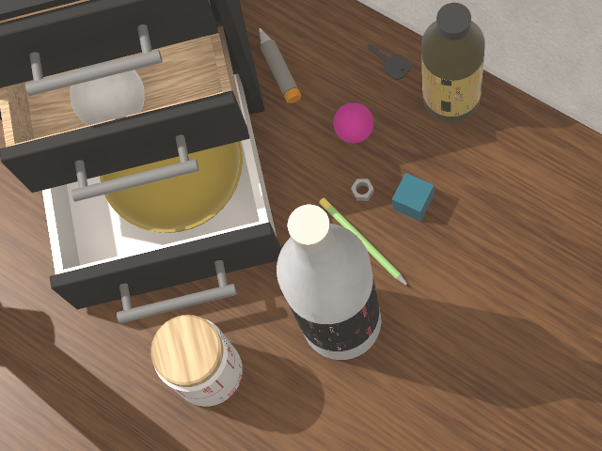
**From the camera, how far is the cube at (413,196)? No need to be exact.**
about 111 centimetres

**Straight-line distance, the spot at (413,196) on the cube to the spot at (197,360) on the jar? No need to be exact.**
about 27 centimetres

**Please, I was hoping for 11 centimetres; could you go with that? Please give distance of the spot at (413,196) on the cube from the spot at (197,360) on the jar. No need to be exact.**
about 27 centimetres

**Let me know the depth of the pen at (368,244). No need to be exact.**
about 113 centimetres

